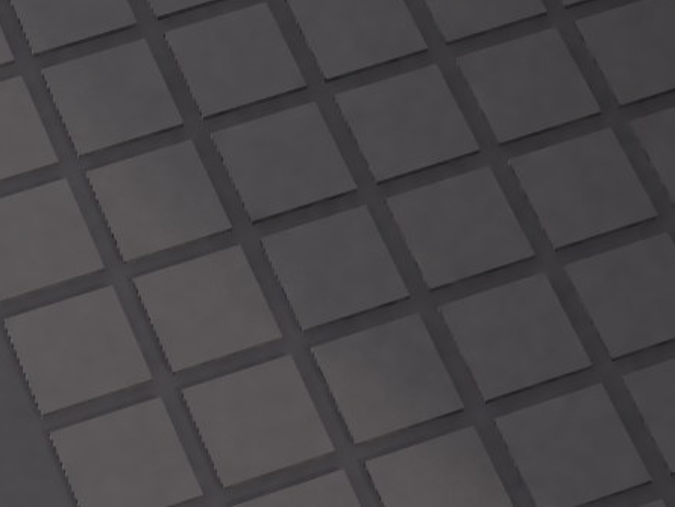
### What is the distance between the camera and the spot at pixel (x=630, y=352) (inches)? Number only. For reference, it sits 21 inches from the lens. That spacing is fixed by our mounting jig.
21

